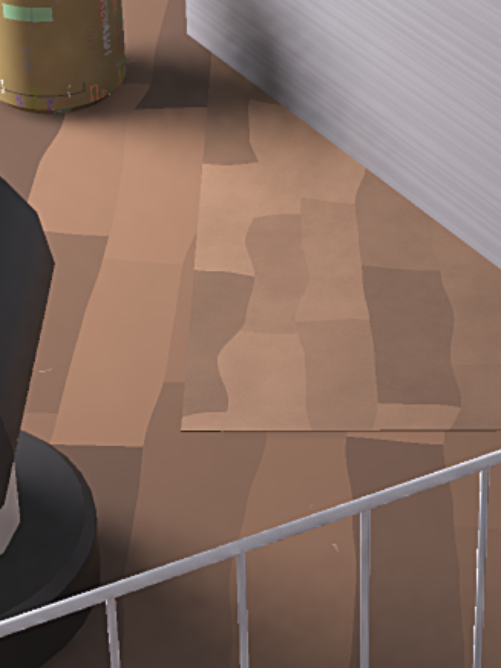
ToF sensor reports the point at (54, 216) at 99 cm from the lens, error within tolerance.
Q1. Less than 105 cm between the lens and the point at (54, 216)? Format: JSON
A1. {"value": true}

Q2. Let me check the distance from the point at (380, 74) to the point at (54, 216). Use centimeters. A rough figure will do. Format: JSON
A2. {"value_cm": 15}

